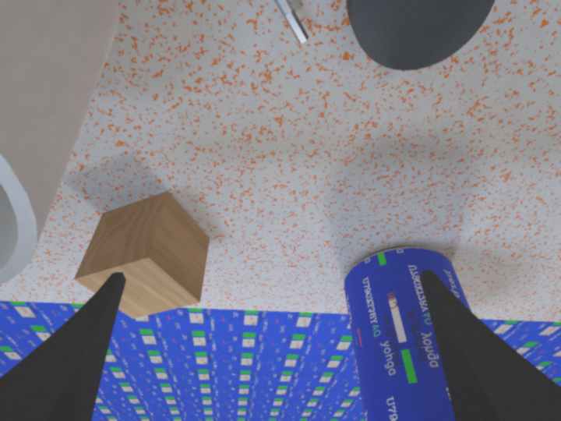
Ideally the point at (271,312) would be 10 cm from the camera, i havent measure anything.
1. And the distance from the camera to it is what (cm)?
216.8
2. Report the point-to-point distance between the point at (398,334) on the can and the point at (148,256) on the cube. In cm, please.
12
